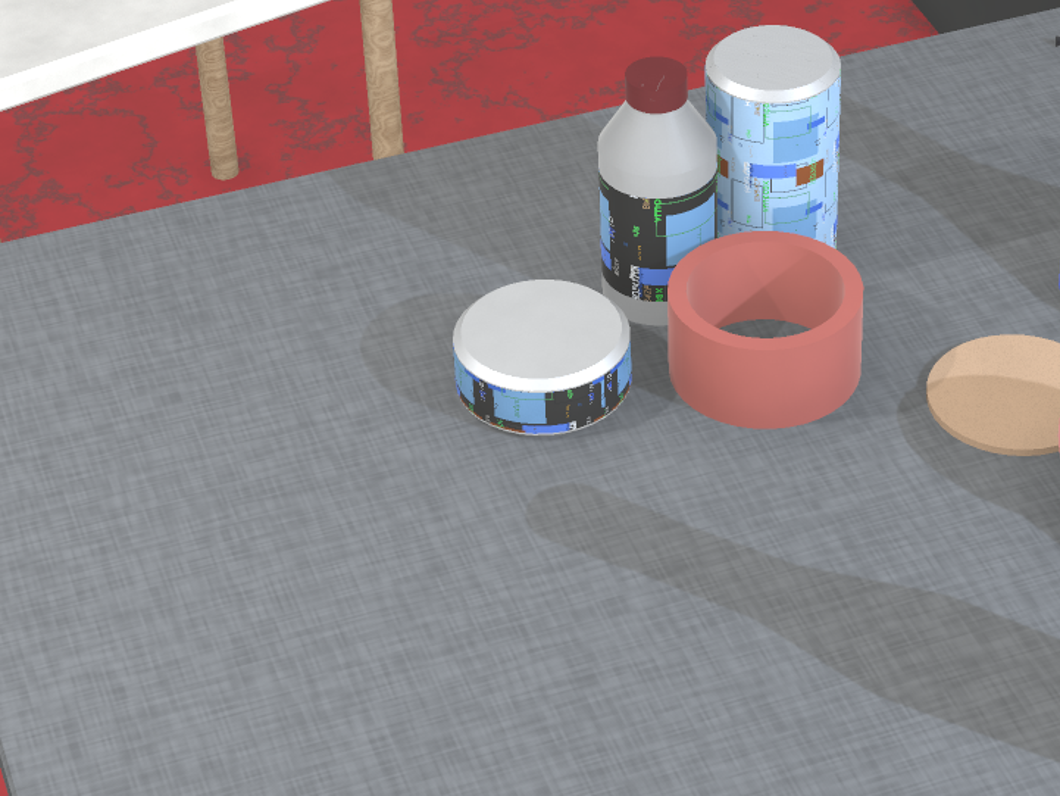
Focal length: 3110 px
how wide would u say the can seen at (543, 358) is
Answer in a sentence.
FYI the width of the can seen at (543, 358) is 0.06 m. It's 0.06 m, as stated.
